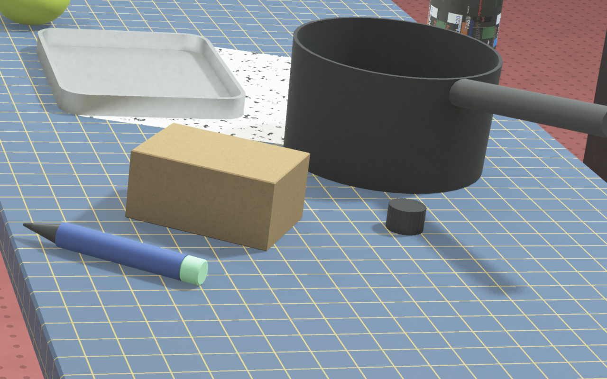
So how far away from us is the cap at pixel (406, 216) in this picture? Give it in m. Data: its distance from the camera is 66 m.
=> Roughly 1.36 m. The 66 m figure must have the wrong number or unit.
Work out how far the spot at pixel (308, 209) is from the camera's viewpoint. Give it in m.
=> 1.39 m
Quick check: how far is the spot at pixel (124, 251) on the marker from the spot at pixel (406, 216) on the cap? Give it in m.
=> 0.23 m
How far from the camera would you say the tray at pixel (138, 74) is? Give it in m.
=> 1.64 m
